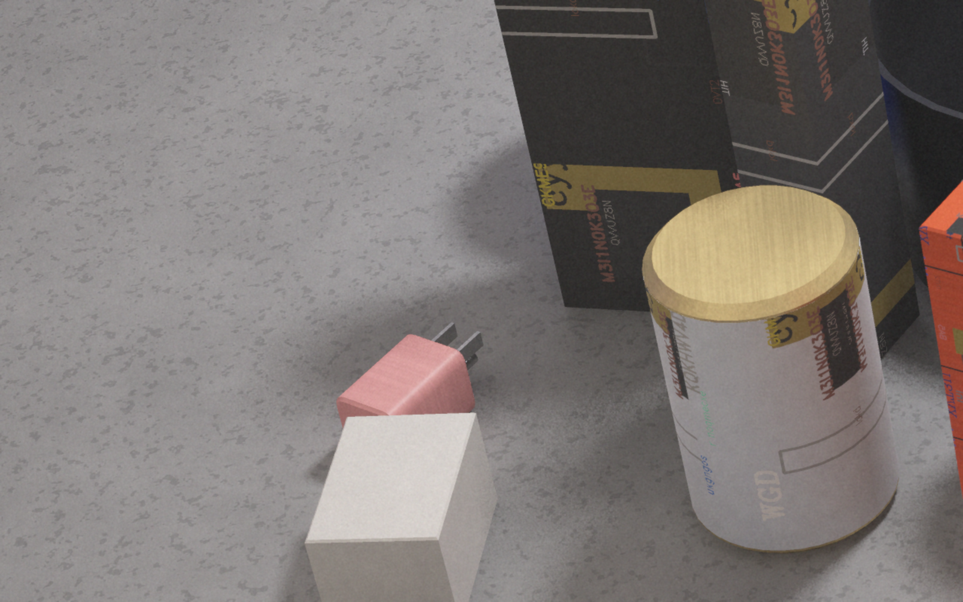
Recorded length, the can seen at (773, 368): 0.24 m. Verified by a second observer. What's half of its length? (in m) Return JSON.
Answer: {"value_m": 0.12}
